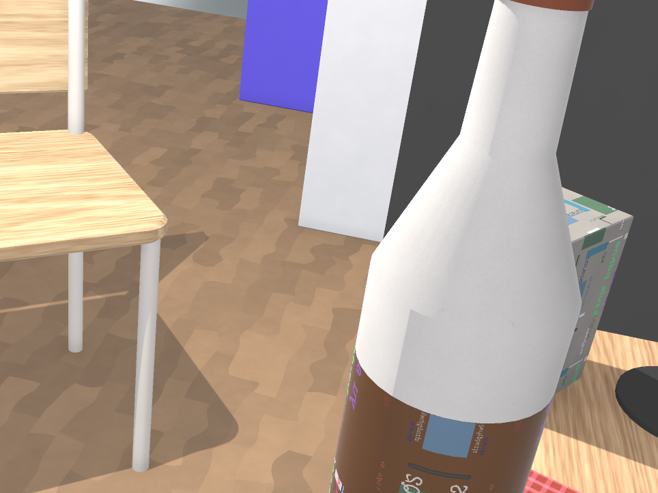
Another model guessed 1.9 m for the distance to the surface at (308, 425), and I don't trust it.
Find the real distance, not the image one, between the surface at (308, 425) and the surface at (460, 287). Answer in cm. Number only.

137.1

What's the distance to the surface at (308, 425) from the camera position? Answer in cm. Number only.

161.1

